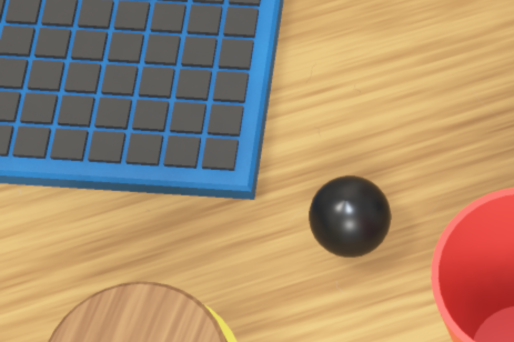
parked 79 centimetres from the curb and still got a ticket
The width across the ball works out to 3.8 centimetres.
